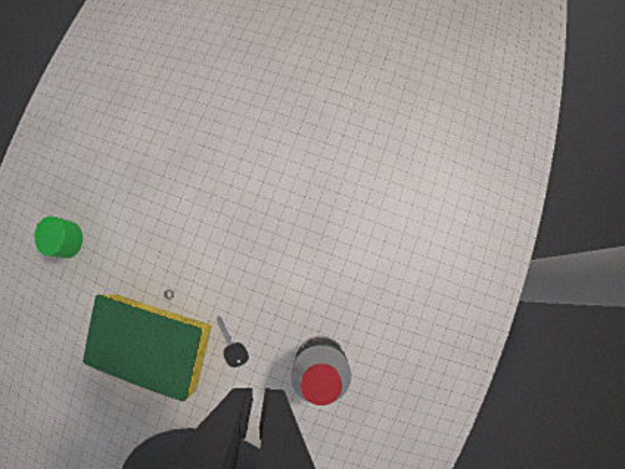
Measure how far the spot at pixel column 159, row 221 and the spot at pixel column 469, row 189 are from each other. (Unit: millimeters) 323
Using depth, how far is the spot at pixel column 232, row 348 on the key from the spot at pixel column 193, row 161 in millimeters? 195
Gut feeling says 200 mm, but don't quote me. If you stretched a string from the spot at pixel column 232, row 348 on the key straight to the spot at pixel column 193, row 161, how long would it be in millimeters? 195
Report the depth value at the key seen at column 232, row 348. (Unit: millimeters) 388
